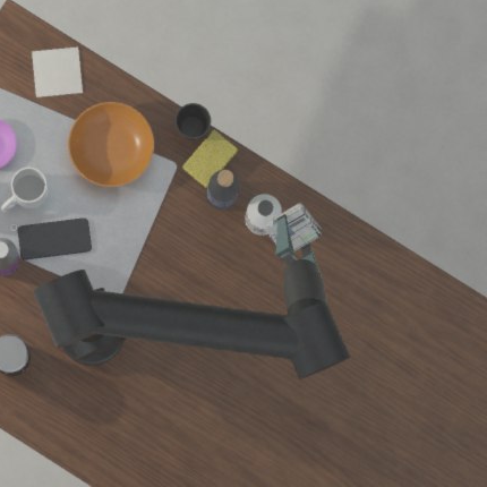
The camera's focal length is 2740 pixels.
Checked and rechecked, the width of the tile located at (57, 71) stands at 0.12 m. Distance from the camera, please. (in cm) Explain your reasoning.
True size = 12.0 cm (given)
Edge pixels: (34, 74), (80, 70)
Apparent size = sqrt((80 - 34)^2 + (74 - 70)^2) = 46 px
Depth = focal length * true size / apparent size = 2740 * 12.0 / 46 = 714.8 cm
